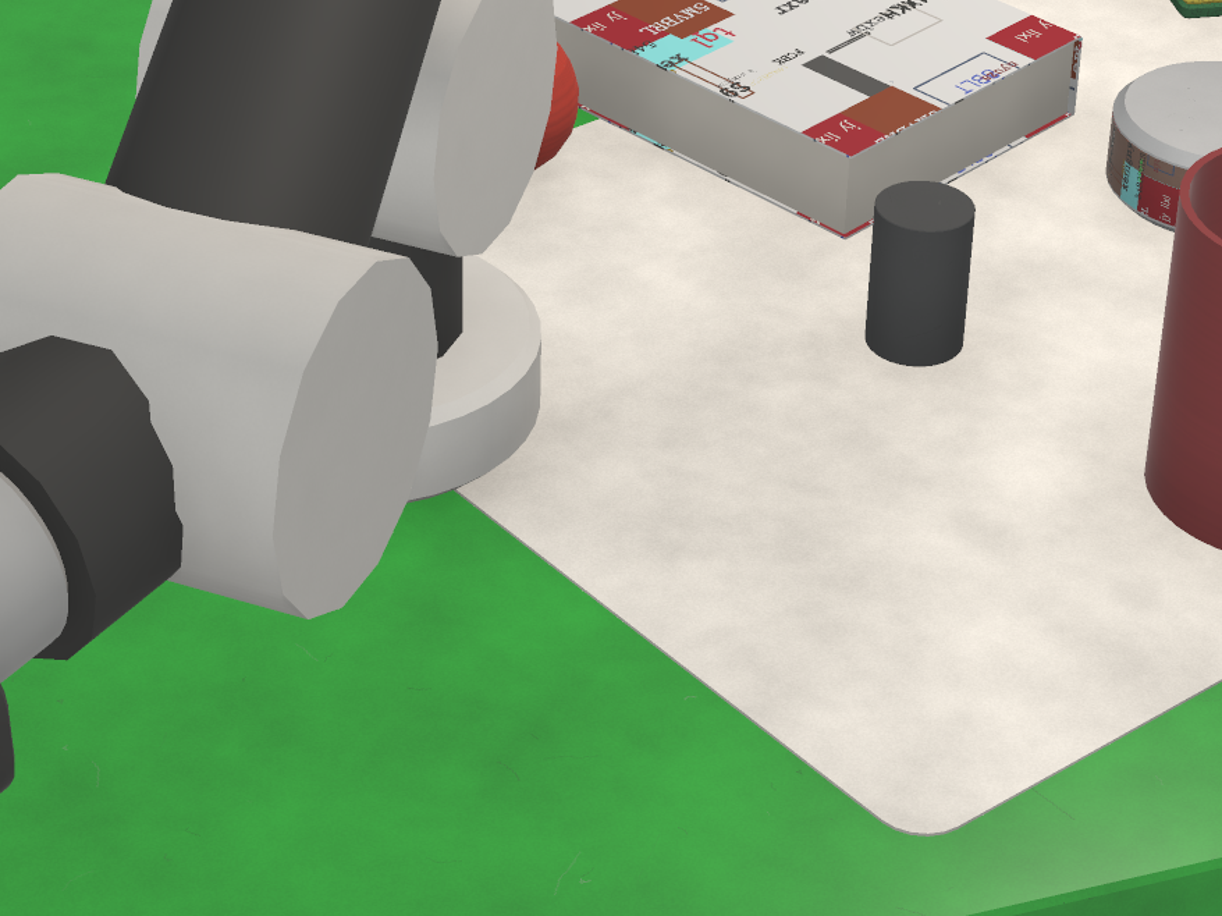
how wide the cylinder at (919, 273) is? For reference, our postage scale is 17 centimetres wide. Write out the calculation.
Depth: about 119.1 cm
Edges: (870, 269), (967, 277)
Span in the image = sqrt((967 - 870)^2 + (277 - 269)^2) = 97 px
Focal length: about 3460 px
Physical span = depth * span in the image / focal length = 119.1 * 97 / 3460 = 3.3 cm
